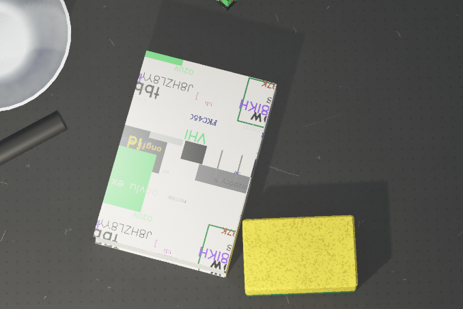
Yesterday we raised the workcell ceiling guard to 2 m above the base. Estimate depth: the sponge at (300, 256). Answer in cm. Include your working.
Real span ≈ 7.6 cm
Opposite edges: (298, 217), (301, 294)
Span in pixels = √((301 − 298)² + (294 − 217)²) = 77 px
Focal length ≈ 2500 px
Distance from the camera = focal length × real span / span in pixels = 2500 × 7.6 / 77 = 246.8 cm
